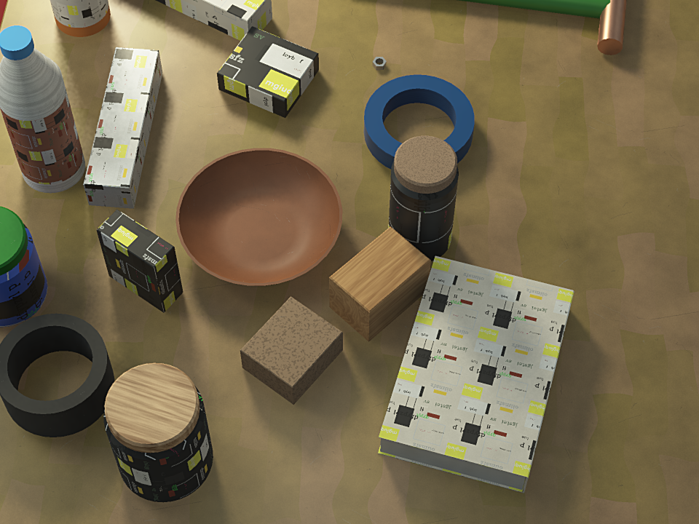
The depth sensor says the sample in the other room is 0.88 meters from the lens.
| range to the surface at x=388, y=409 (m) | 1.25 |
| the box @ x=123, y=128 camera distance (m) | 1.41 |
